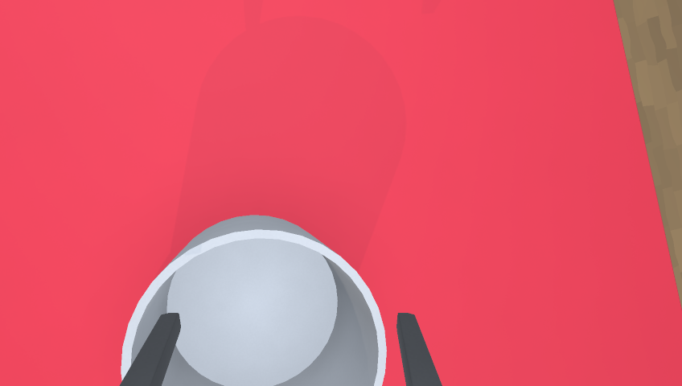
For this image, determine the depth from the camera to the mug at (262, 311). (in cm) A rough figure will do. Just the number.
27
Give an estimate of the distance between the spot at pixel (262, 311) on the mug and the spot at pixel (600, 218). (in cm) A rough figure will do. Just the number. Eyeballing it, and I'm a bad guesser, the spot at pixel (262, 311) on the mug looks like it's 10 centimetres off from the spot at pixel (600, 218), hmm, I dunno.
20
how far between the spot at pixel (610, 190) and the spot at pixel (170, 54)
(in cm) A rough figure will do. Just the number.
25
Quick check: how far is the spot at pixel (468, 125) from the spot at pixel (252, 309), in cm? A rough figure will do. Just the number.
15
